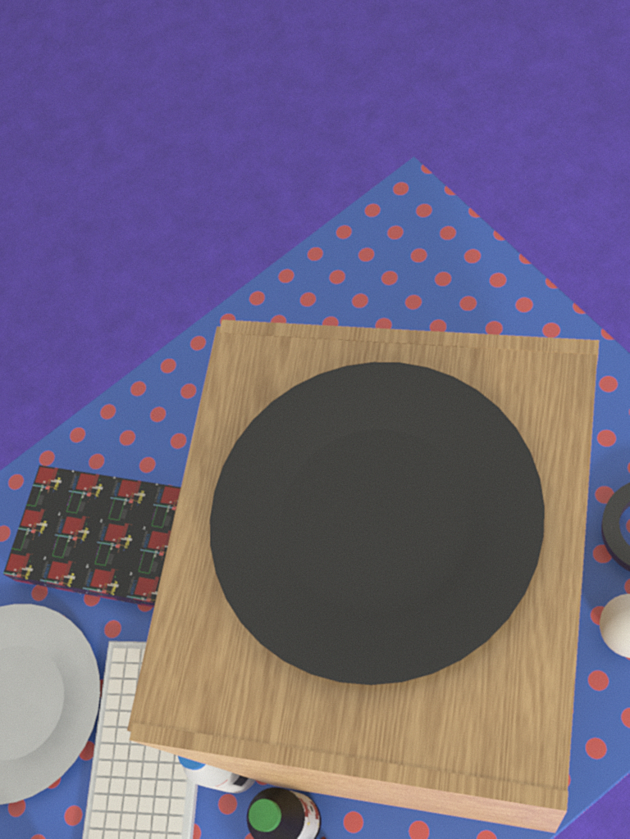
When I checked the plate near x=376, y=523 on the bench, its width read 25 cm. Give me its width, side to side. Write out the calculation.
True size ≈ 25.0 cm (given)
There's nothing to calculate: the width is 25.0 cm.
